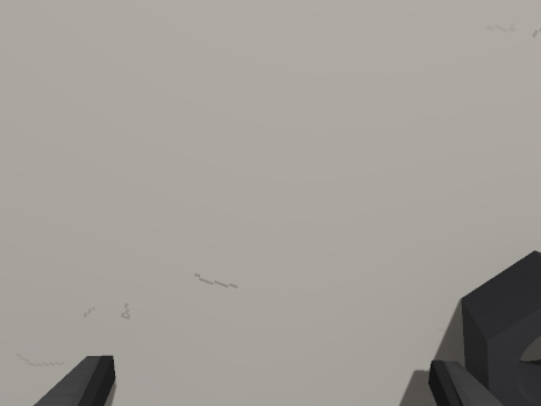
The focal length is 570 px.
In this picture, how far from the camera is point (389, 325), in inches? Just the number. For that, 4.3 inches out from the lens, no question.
4.3
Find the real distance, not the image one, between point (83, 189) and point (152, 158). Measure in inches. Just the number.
0.5
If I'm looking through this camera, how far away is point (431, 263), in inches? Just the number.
4.1
